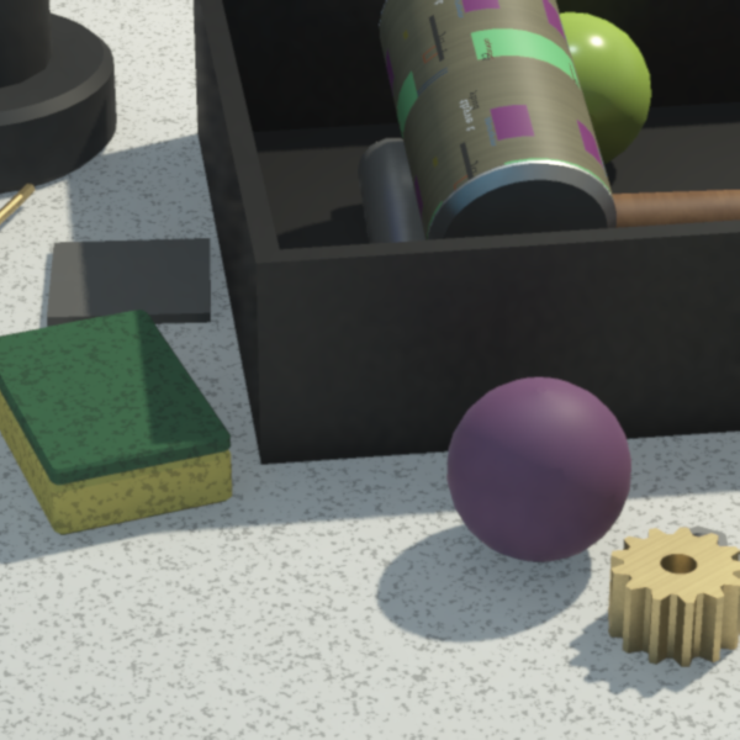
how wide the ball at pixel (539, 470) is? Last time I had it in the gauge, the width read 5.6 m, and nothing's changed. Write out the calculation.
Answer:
5.6 m can't be right, so I'll go by the picture.
Depth ≈ 85.6 cm
Opposite edges: (474, 405), (604, 535)
Size in pixels = √((604 - 474)² + (535 - 405)²) = 184 px
Focal length ≈ 2820 px
Actual size = depth × size in pixels / focal length = 85.6 × 184 / 2820 = 5.6 cm
